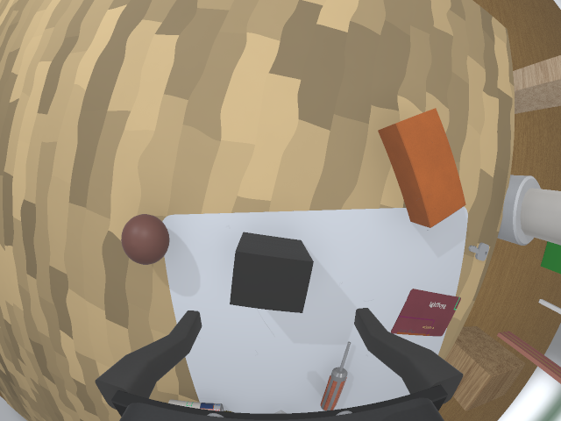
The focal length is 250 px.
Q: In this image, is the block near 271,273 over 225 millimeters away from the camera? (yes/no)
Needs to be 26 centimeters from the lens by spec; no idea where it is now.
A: no
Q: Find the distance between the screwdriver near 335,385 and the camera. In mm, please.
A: 205 millimeters
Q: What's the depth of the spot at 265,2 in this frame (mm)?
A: 169 millimeters
